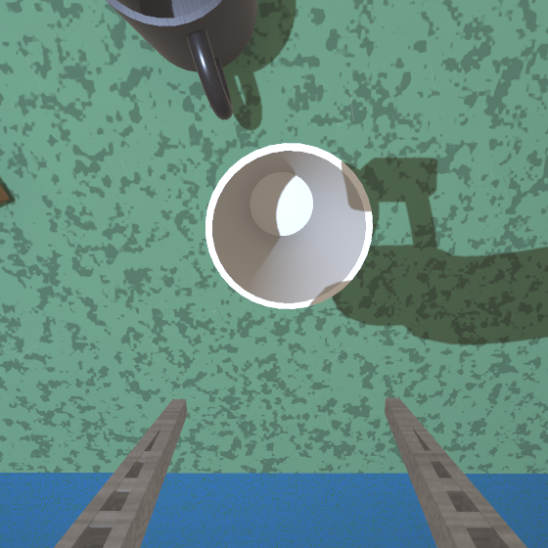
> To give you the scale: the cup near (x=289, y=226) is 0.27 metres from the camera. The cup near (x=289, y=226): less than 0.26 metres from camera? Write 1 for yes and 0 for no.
0
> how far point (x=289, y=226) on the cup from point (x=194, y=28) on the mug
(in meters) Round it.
0.14
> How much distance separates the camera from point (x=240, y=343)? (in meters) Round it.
0.31
